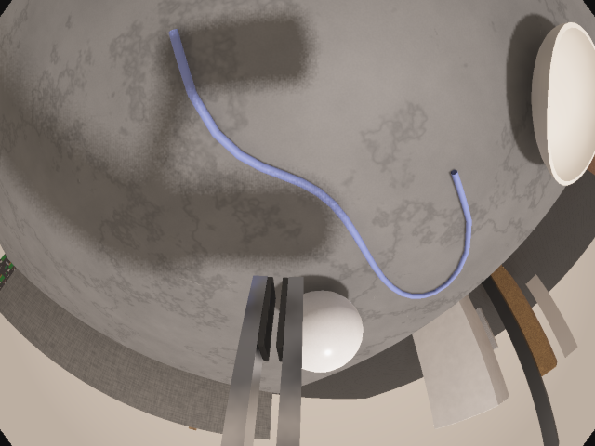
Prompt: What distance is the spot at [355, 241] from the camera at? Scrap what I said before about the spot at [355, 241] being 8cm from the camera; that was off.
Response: 12.4cm.

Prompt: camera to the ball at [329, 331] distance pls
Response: 11.4cm.

